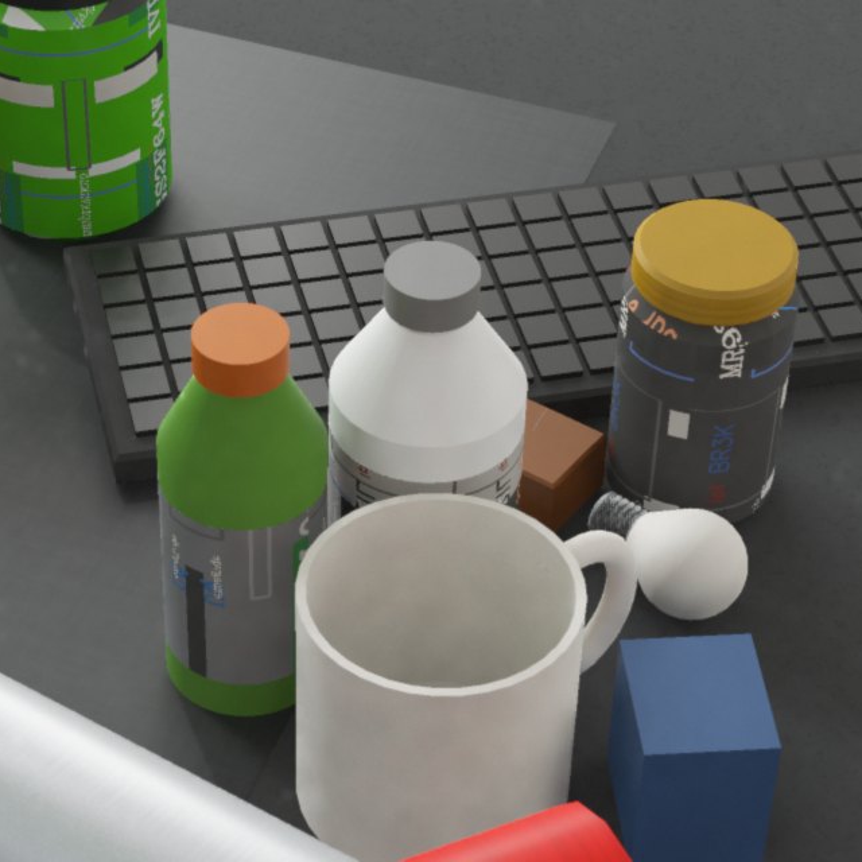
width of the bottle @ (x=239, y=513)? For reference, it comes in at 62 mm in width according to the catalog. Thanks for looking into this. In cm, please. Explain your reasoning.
Real size = 6.2 cm, as given
So the width is 6.2 cm.
